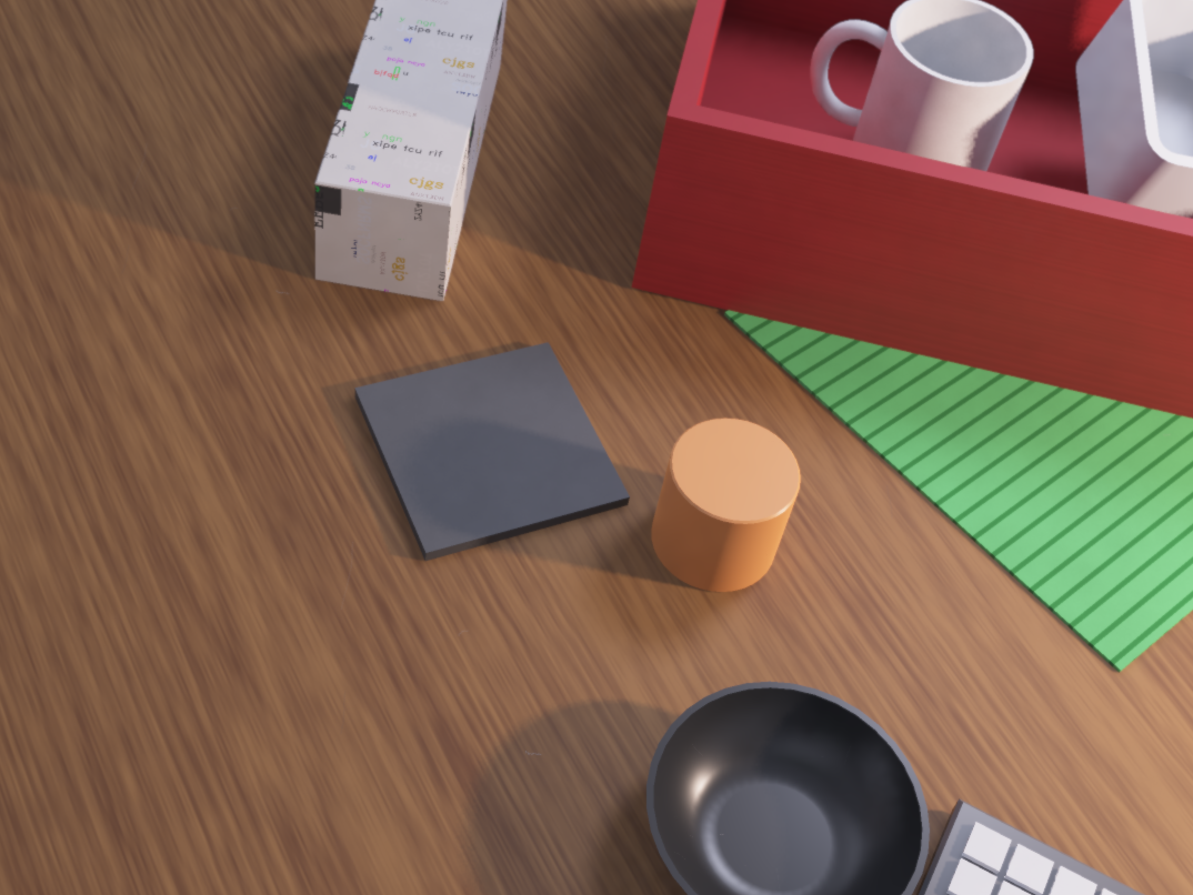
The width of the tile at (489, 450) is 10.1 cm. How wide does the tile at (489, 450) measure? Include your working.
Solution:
Physical span: about 10.1 cm (from the question)
So the width is 10.1 cm.
